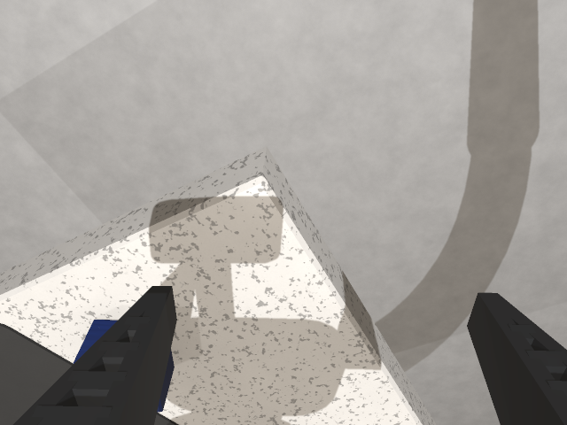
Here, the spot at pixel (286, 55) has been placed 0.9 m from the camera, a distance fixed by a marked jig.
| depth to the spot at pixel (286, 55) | 0.9 m. |
